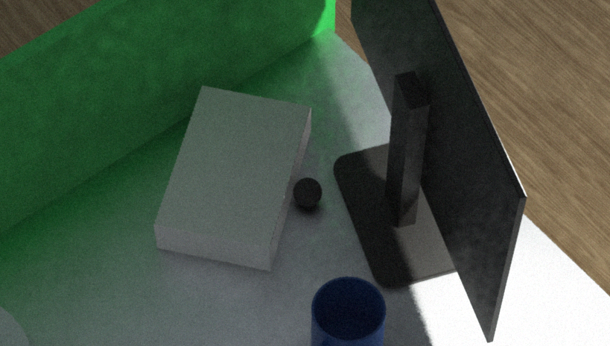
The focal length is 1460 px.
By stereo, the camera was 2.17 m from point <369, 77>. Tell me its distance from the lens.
The depth is 2.17 m.

